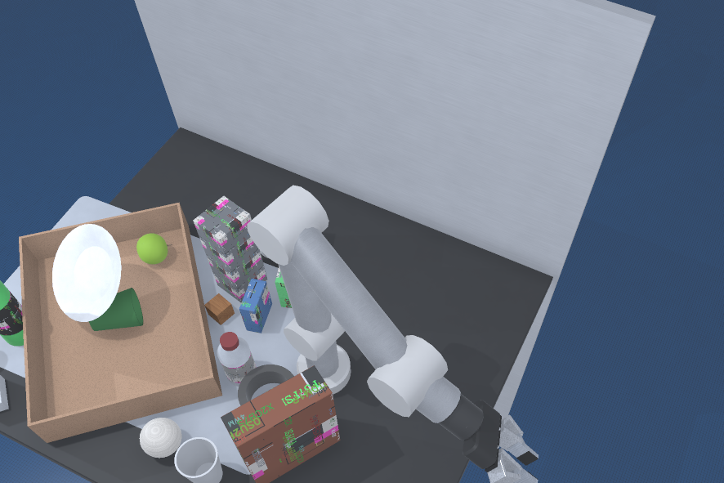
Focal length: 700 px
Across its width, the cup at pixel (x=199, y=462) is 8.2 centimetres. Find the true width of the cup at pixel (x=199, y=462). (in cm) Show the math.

True span ~ 8.2 cm (as stated)
There's nothing to calculate: the width is 8.2 cm.
